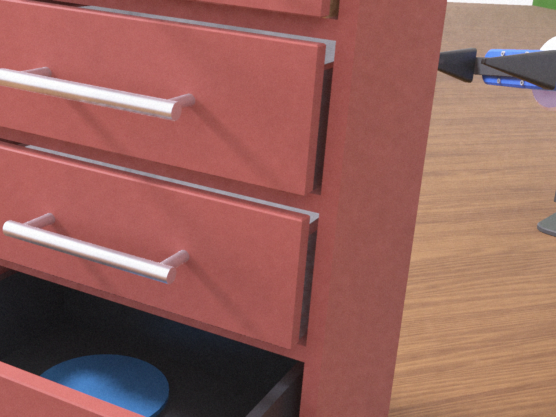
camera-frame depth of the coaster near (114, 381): 25 inches.
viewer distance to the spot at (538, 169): 68 inches.
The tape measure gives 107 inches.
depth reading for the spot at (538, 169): 107 inches.
